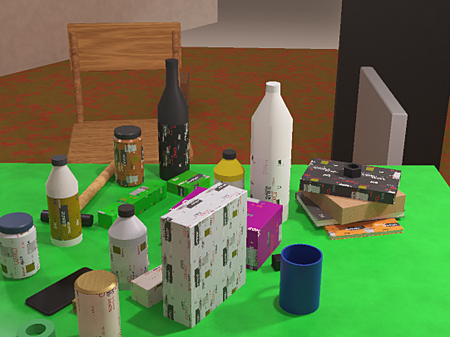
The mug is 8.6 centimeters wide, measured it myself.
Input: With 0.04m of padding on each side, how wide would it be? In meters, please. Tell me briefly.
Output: It works out to 0.166m.
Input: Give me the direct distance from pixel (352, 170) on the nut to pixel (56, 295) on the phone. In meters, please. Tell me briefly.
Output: As the crow flies, pixel (352, 170) on the nut to pixel (56, 295) on the phone is 0.814m.
